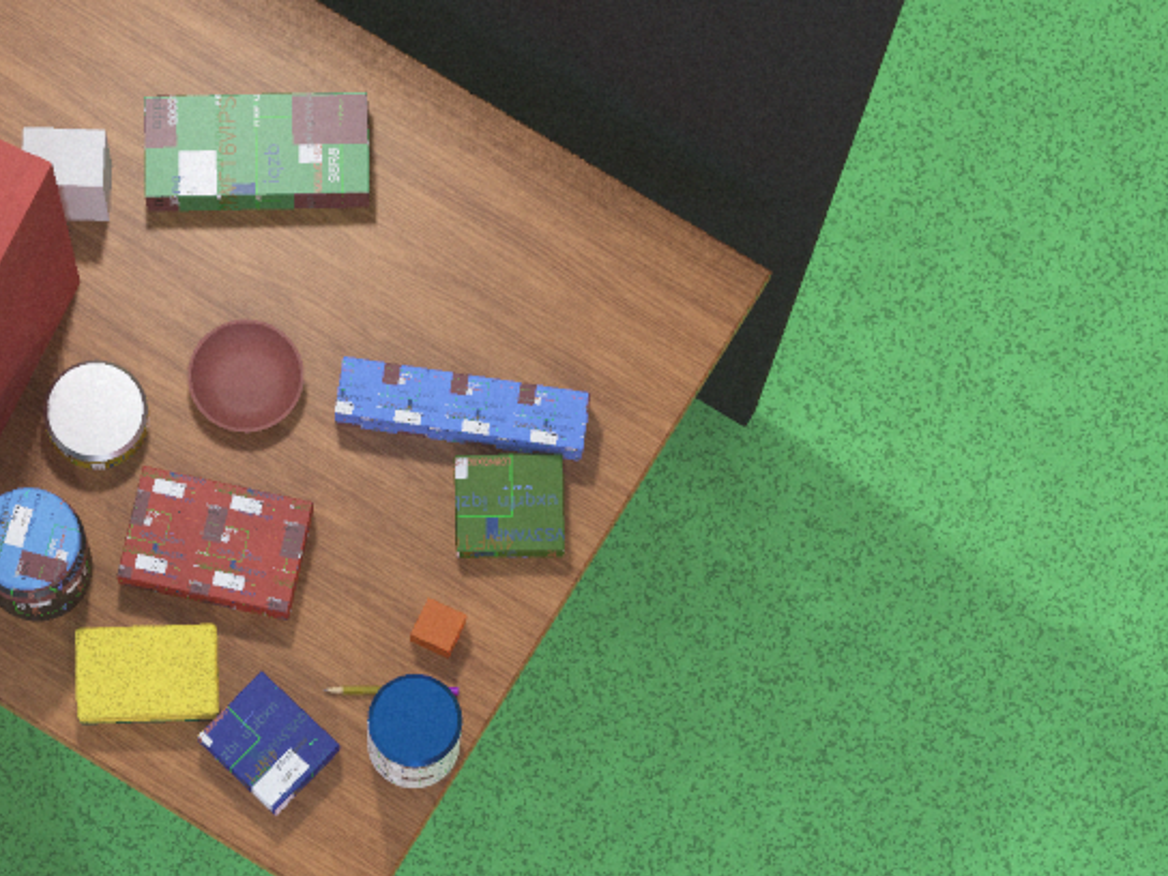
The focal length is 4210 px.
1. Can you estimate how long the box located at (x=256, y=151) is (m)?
0.18 meters.
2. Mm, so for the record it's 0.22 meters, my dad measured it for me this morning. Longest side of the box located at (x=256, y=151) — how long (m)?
0.22 meters.
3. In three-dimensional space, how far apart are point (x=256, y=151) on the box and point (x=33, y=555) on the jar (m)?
Straight line: 0.48 meters.
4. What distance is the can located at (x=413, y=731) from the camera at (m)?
That's 3.95 meters.
